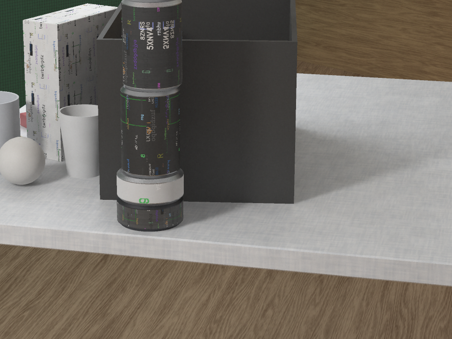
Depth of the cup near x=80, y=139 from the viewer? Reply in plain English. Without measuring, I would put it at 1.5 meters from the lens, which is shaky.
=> It's 1.83 meters away.
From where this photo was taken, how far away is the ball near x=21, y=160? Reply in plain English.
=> Estimated at 1.79 meters.
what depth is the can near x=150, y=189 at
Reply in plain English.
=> Roughly 1.62 meters.
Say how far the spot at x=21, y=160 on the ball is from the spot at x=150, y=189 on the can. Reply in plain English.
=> approx 0.25 meters
